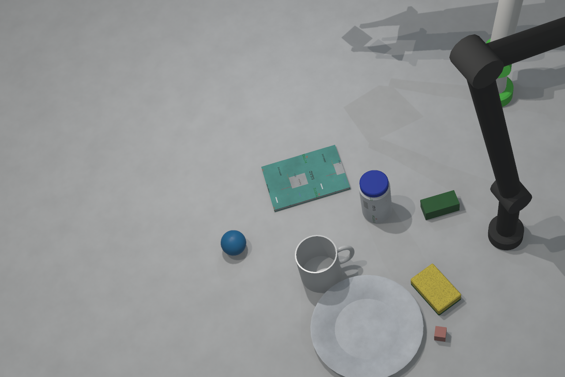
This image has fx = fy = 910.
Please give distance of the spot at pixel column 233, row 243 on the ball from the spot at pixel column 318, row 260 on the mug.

The straight-line distance between the spot at pixel column 233, row 243 on the ball and the spot at pixel column 318, row 260 on the mug is 0.19 m.

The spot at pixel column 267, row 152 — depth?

The range from the camera to the spot at pixel column 267, row 152 is 2.15 m.

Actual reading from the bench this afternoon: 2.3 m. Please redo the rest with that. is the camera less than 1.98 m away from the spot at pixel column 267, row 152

no

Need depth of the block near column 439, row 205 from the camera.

The scene depth at the block near column 439, row 205 is 2.11 m.

